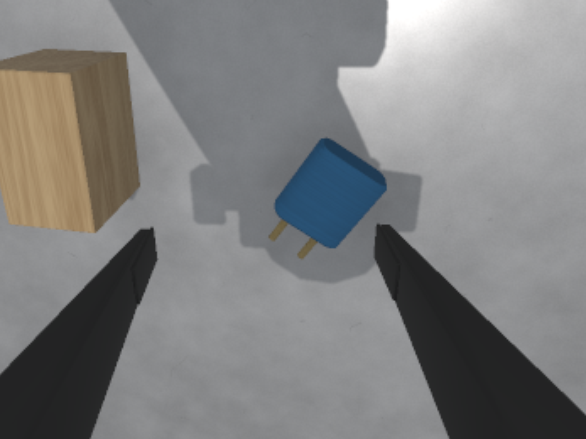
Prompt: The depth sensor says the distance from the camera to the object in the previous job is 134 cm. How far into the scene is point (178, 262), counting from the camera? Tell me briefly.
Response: The camera is separated from point (178, 262) by 28.3 cm.

